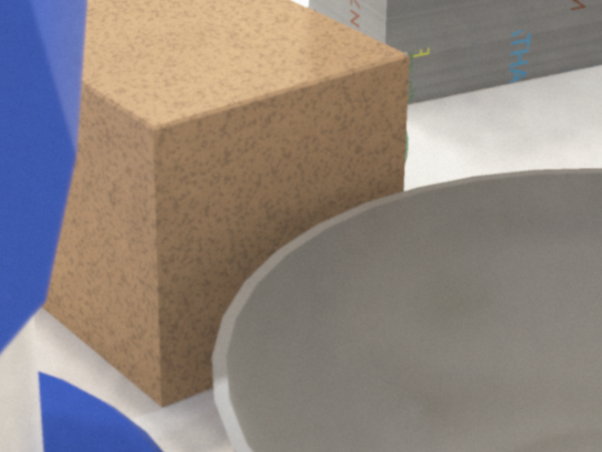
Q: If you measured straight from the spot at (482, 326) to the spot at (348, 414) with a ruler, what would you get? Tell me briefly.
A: Measured point to point, the spot at (482, 326) and the spot at (348, 414) are 5.1 cm apart.
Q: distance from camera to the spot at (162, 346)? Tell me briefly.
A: The camera is separated from the spot at (162, 346) by 42.8 cm.
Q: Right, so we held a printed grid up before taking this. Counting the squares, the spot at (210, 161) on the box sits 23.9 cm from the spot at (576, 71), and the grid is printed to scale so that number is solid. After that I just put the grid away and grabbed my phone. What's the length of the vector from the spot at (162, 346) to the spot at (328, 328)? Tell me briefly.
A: The 3D distance between the spot at (162, 346) and the spot at (328, 328) comes to 4 cm.
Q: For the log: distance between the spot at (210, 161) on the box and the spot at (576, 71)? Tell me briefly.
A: Straight-line distance, the spot at (210, 161) on the box to the spot at (576, 71): 23.9 cm.
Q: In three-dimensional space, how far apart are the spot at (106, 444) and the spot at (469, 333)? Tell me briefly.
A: Going straight from the spot at (106, 444) to the spot at (469, 333) covers 10.8 cm.
